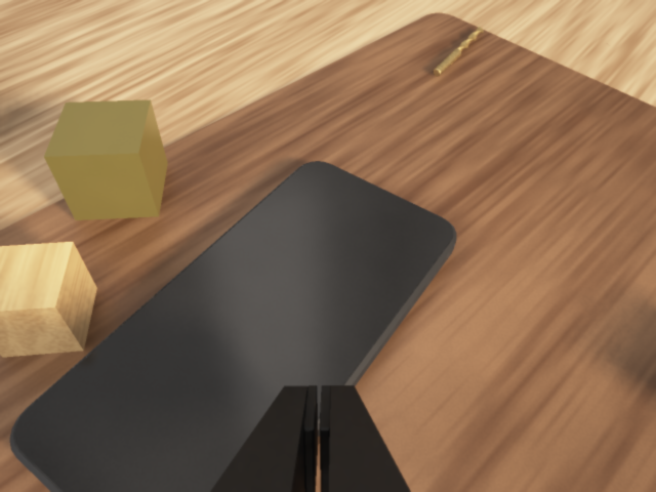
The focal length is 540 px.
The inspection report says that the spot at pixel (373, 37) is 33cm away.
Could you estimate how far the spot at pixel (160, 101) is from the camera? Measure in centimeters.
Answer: 28cm.
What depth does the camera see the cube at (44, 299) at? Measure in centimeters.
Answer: 17cm.
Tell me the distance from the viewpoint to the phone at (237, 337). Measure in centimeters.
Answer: 18cm.
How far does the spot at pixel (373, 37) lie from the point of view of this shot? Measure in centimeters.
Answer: 33cm.
